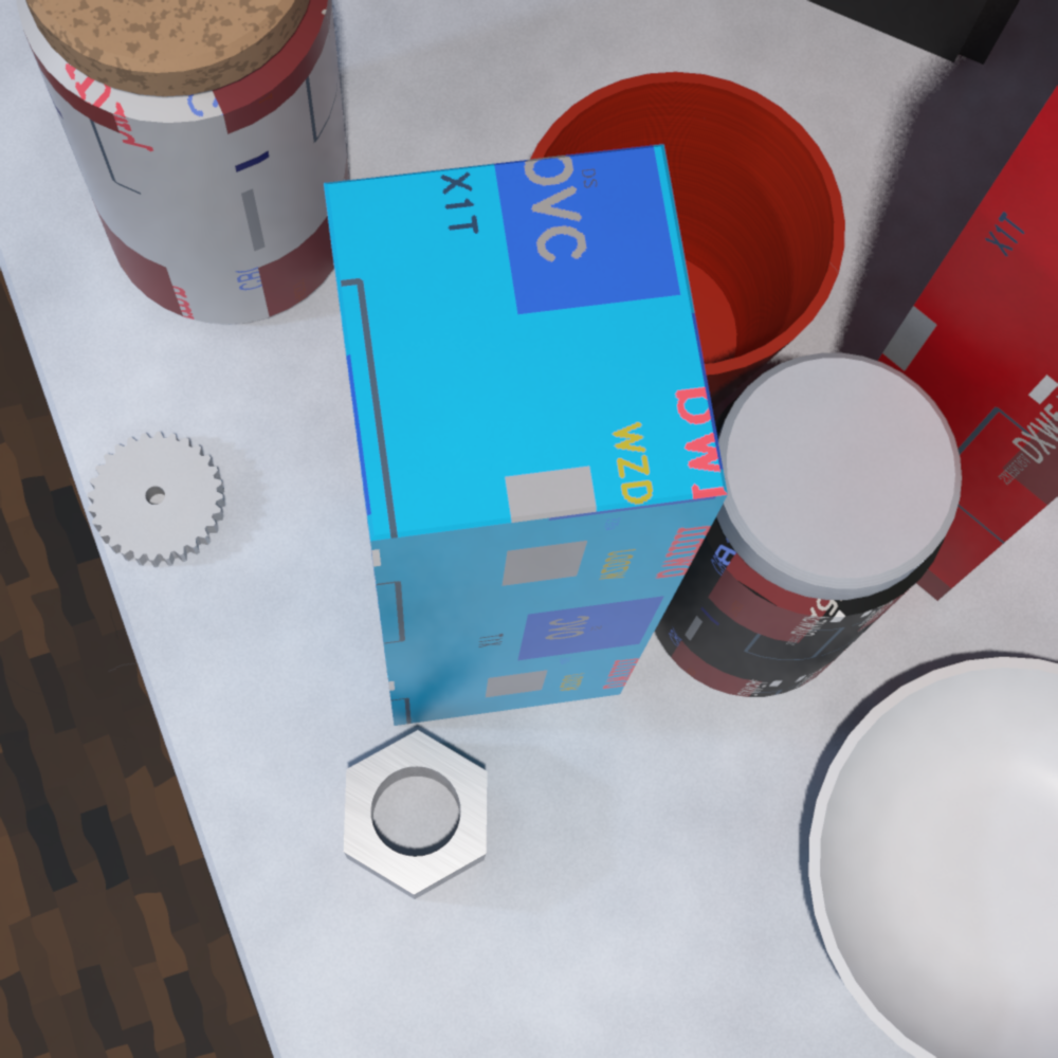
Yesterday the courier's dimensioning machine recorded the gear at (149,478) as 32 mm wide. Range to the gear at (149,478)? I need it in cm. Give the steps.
Real size = 3.2 cm, as given
Opposite edges: (98, 533), (212, 466)
Apparent size = √((212 - 98)² + (533 - 466)²) = 132 px
Focal length ≈ 1870 px
Distance = focal length · real size / apparent size = 1870 · 3.2 / 132 = 45.3 cm
